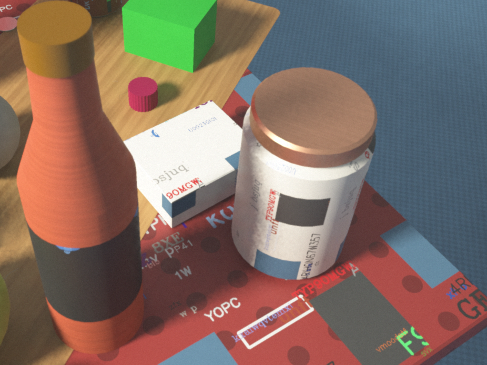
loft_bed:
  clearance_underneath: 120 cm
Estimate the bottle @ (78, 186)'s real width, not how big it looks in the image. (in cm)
5.8
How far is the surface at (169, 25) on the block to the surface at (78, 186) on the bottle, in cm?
29.7
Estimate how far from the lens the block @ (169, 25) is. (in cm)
58.3
